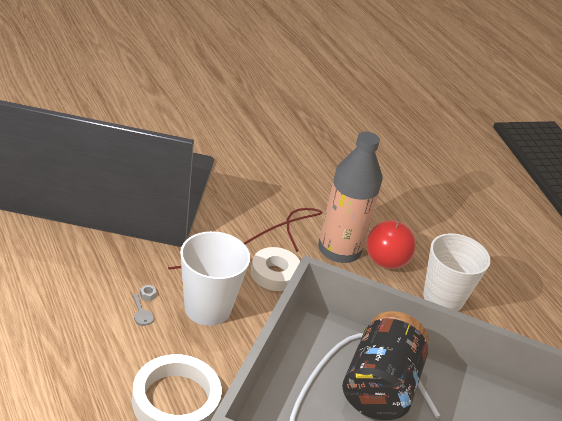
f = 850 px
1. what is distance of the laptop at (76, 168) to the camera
113.2 cm
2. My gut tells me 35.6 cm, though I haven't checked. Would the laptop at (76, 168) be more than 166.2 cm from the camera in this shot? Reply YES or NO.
NO
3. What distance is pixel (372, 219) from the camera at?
133.7 cm
